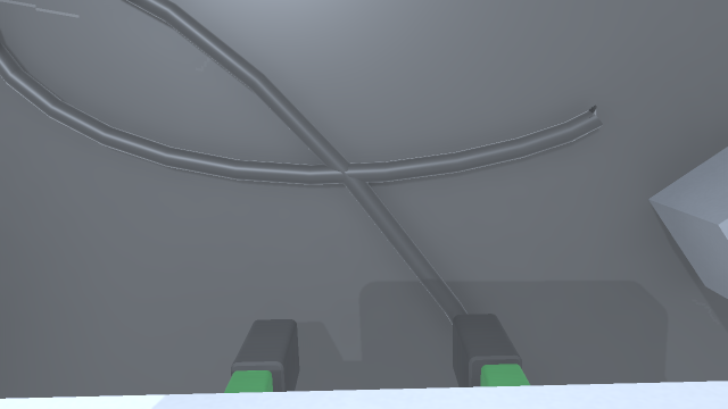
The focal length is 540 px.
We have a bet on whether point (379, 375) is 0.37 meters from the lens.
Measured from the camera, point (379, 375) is 0.143 meters away.
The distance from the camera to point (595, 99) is 0.128 meters.
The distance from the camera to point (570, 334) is 0.14 meters.
